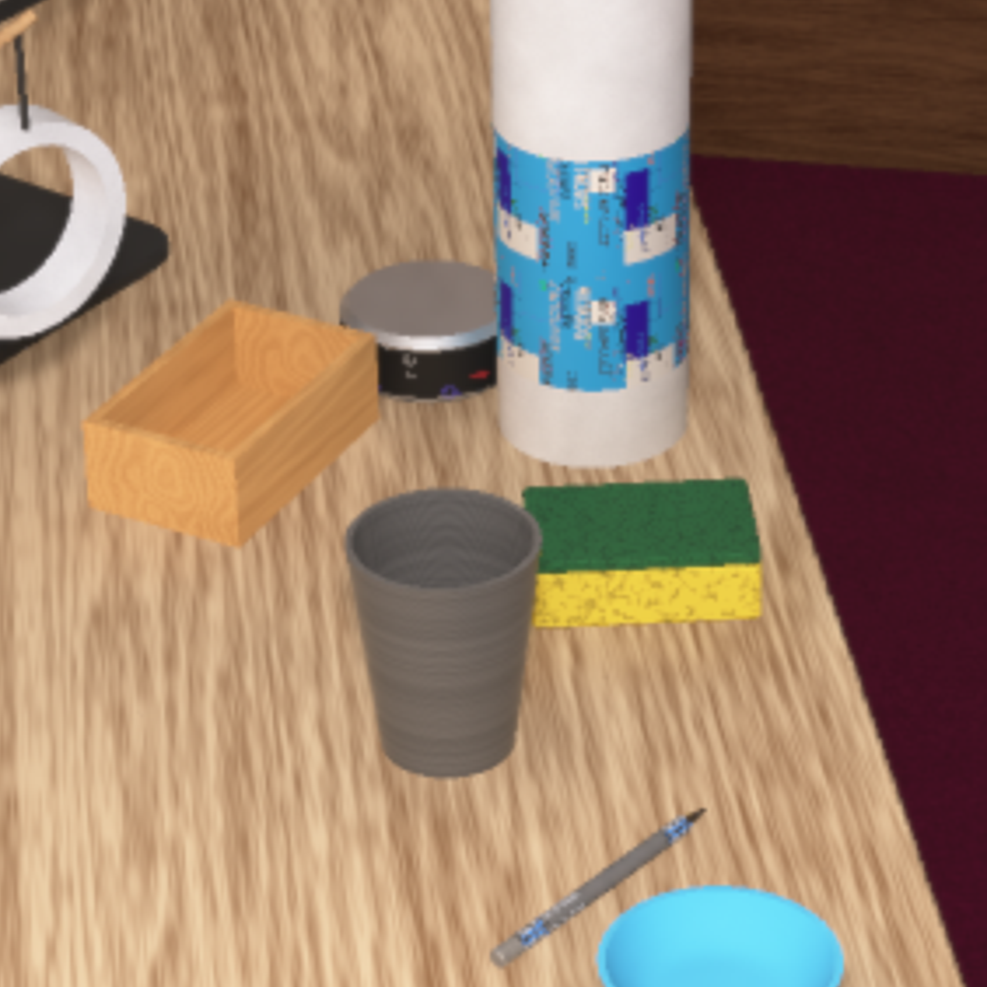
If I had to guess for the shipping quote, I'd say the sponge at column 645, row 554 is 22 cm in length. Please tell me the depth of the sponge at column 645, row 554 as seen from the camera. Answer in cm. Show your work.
Actual span ~ 9.2 cm
Endpoints: (539, 557), (756, 548)
Span in the image = sqrt((756 - 539)**2 + (557 - 548)**2) = 217 px
Focal length ~ 4220 px
Depth = focal length * actual span / span in the image = 4220 * 9.2 / 217 = 178.9 cm
